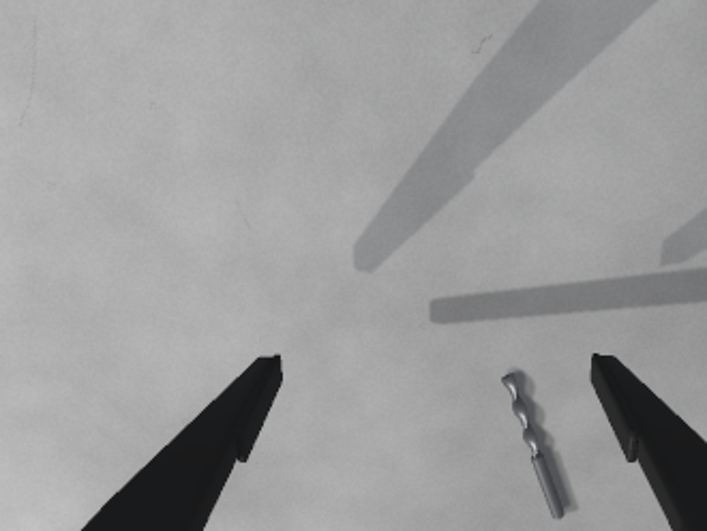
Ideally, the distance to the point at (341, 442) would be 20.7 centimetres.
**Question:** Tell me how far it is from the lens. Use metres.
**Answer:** 0.204 m.

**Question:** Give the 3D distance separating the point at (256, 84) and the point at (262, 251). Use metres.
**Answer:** 0.043 m.

